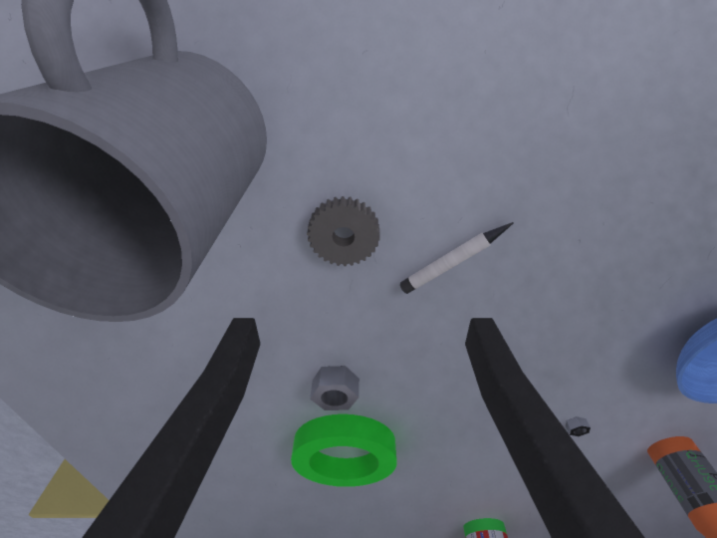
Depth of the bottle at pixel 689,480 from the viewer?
36.3 cm.
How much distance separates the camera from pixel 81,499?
147.5 cm.
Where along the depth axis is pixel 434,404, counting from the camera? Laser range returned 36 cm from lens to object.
36 cm.
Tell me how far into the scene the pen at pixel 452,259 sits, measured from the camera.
24.1 cm.
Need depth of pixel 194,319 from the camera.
29 cm.
